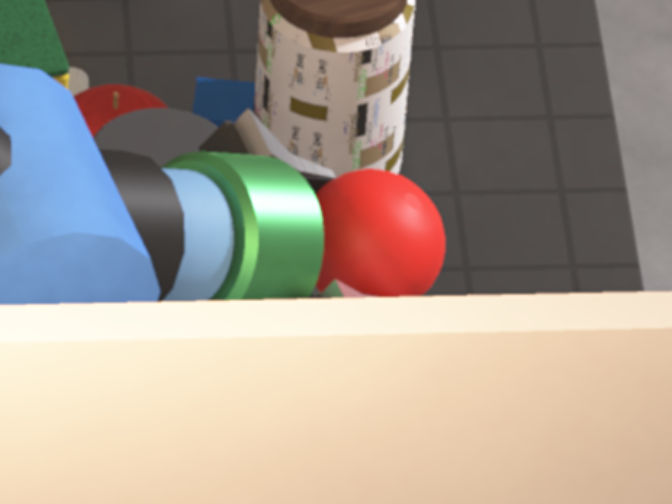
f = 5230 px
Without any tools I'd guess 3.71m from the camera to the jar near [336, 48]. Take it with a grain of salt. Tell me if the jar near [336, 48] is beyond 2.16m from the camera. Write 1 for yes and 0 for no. 1
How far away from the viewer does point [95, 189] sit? Approximately 2.25m
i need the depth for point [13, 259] Approximately 2.21m
